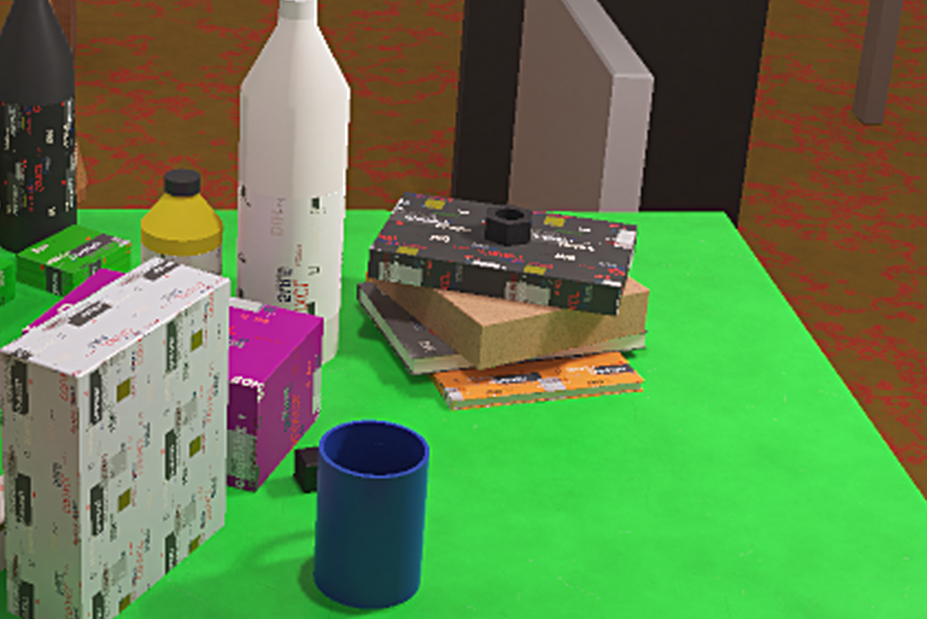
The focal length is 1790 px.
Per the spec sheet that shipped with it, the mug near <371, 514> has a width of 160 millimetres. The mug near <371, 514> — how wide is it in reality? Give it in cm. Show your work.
Physical size ≈ 16.0 cm (from the question)
So the width is 16.0 cm.
